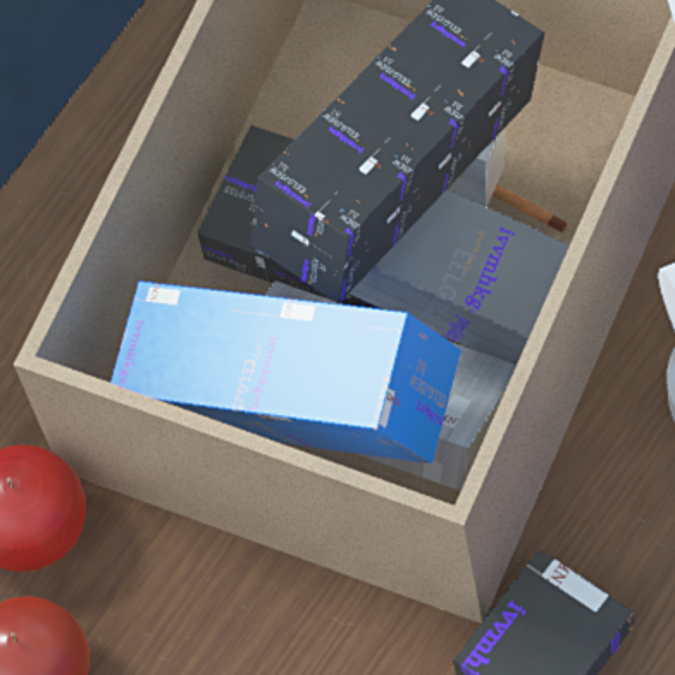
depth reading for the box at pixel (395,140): 7.6 feet
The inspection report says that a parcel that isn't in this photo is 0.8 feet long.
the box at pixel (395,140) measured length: 0.7 feet
